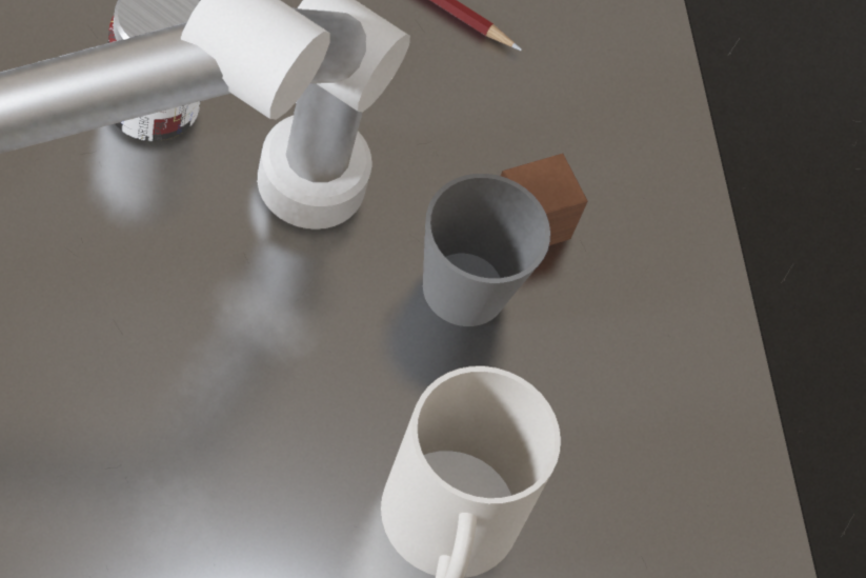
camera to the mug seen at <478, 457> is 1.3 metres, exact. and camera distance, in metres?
It's 1.3 metres away.

